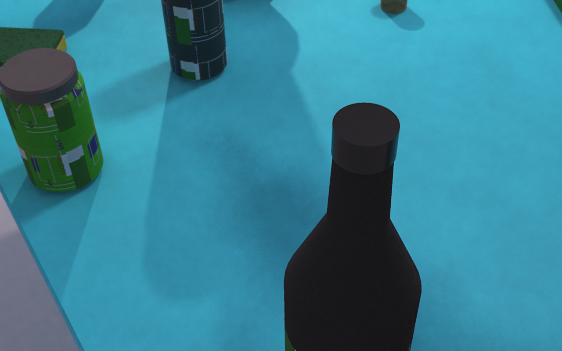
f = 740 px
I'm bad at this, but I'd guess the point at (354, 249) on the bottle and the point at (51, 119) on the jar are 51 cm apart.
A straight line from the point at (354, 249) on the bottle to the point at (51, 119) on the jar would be 39 cm long.
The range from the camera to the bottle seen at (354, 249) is 36 cm.
